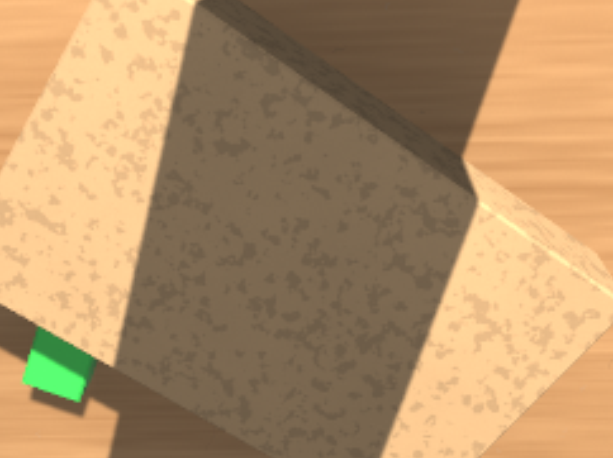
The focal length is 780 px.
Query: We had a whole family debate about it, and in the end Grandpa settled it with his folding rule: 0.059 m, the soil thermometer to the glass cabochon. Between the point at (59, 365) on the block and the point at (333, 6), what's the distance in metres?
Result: 0.126 m
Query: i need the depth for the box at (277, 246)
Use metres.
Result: 0.185 m
